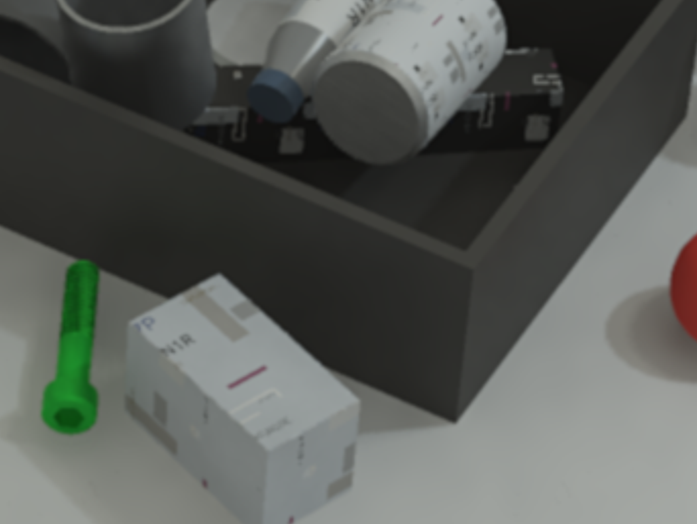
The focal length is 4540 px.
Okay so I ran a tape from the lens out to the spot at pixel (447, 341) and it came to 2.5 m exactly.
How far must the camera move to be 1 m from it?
That comes to 1.5 m.
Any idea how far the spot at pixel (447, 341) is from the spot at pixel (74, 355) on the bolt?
Straight line: 0.2 m.
